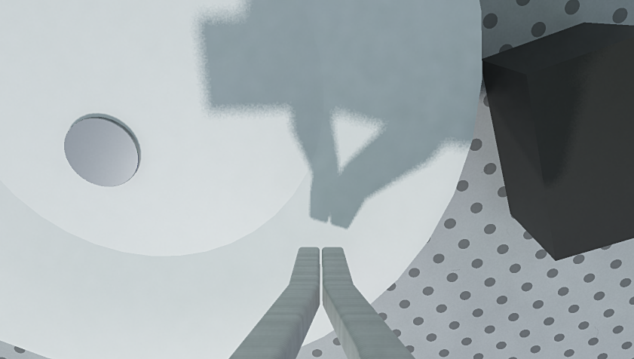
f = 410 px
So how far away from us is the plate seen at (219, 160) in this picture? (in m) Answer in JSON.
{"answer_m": 0.143}

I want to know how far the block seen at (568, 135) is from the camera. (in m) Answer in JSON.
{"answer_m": 0.113}

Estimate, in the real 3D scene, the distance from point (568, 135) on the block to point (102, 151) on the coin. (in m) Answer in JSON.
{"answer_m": 0.145}

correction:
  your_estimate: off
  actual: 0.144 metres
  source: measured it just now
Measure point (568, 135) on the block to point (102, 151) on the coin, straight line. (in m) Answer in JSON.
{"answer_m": 0.144}

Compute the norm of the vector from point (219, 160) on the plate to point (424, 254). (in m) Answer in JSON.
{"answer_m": 0.088}

